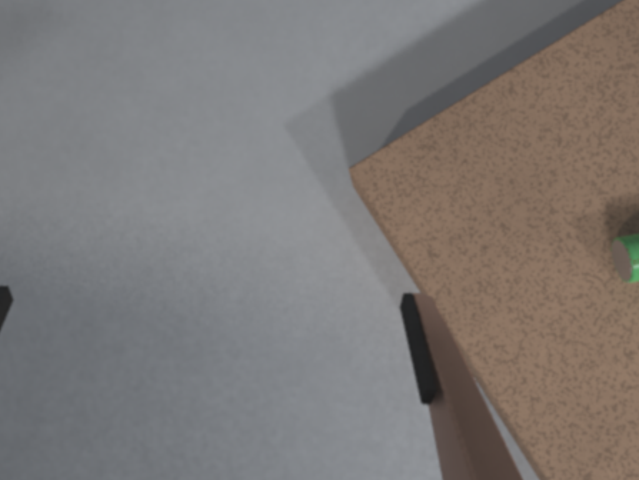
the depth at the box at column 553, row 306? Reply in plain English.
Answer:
About 25.6 cm.
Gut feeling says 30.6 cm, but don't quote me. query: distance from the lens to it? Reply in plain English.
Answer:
It's 25.6 cm away.
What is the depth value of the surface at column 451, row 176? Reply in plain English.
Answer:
That's 26.8 cm.
